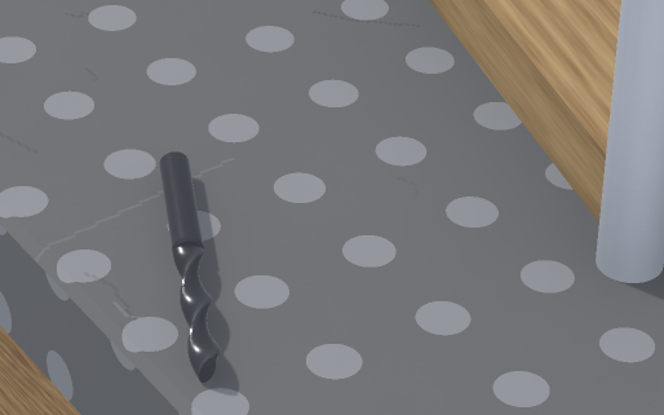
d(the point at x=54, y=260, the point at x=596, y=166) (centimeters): 10.5
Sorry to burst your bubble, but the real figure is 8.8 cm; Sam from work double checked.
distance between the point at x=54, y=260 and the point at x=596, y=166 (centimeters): 8.8
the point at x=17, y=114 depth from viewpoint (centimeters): 50.1
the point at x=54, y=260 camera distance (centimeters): 46.8
